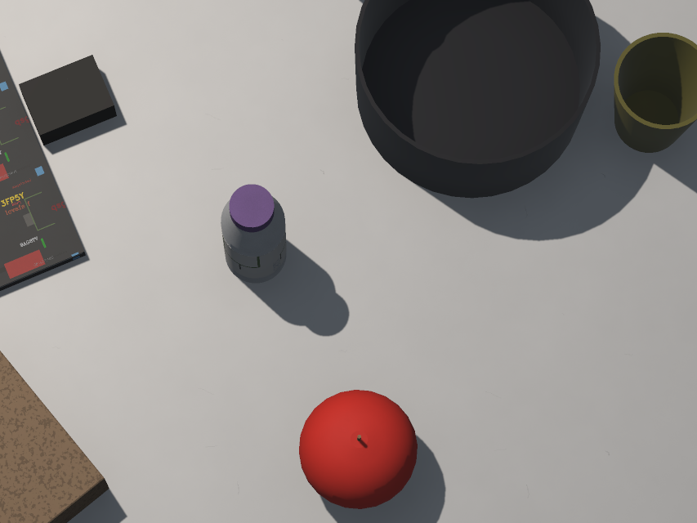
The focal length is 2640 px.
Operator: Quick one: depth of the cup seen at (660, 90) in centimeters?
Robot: 191 centimeters
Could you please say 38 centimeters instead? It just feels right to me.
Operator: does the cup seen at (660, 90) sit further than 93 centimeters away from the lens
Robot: yep
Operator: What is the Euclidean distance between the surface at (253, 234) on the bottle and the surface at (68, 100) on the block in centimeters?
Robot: 20 centimeters
